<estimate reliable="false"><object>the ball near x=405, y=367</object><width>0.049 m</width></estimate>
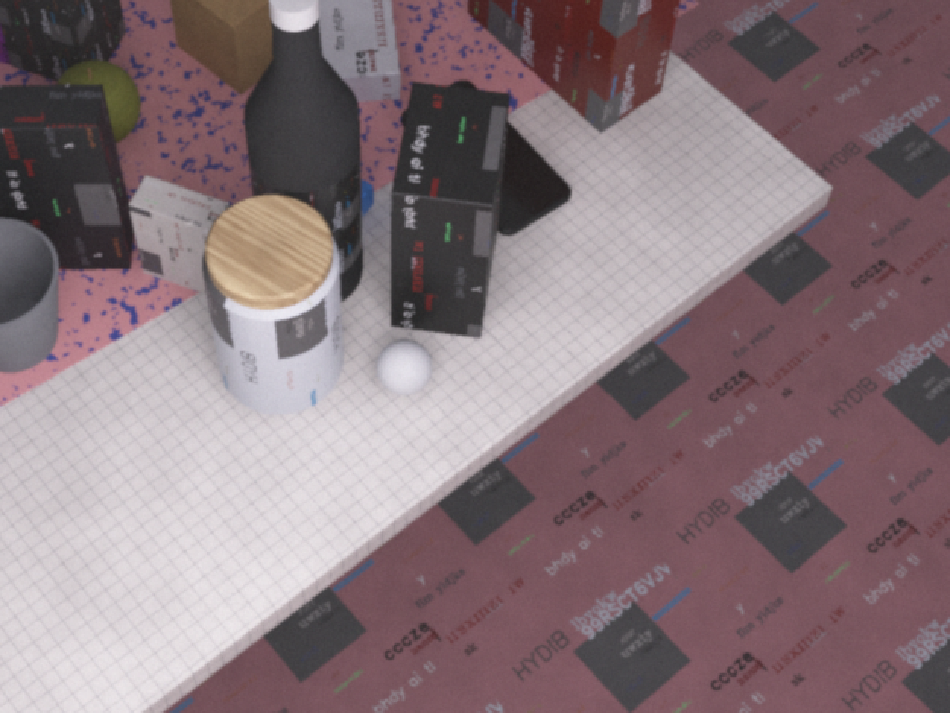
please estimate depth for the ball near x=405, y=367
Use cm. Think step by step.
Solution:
Actual size ≈ 3.8 cm
Edge pixels: (377, 367), (432, 367)
Size in the image = 432 − 377 = 55 px
Focal length ≈ 1700 px
Distance = focal length × actual size ÷ size in the image = 1700 × 3.8 ÷ 55 = 117.5 cm
